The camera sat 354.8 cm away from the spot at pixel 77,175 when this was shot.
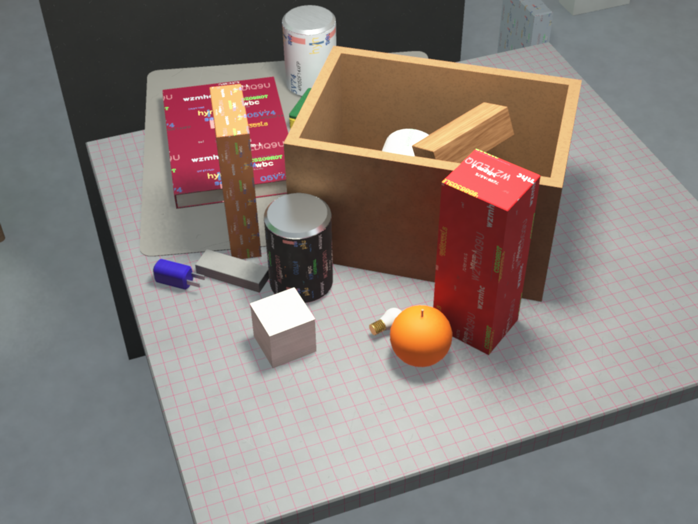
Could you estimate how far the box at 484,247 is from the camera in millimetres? 1370
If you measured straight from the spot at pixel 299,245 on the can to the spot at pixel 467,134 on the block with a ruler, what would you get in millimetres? 313
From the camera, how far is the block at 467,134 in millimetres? 1552
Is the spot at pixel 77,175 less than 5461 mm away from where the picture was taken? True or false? True.
